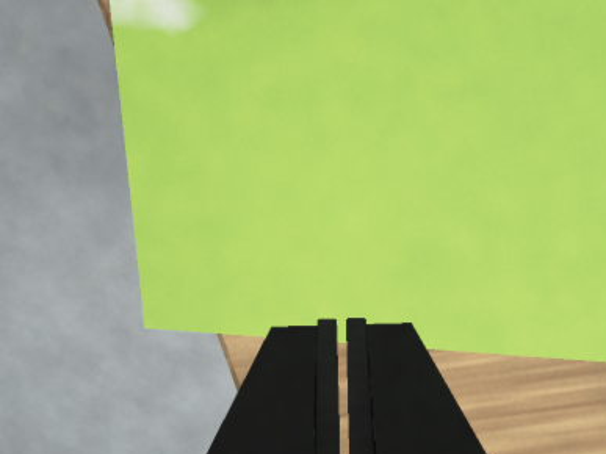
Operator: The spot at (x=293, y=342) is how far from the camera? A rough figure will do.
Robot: About 0.09 meters
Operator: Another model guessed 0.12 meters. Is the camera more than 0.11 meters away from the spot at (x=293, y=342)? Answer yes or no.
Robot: No
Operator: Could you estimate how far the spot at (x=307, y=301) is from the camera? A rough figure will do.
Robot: About 0.17 meters
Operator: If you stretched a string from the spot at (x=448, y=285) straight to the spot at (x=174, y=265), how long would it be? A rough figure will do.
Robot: About 0.05 meters
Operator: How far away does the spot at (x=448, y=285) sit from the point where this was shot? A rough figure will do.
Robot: About 0.16 meters
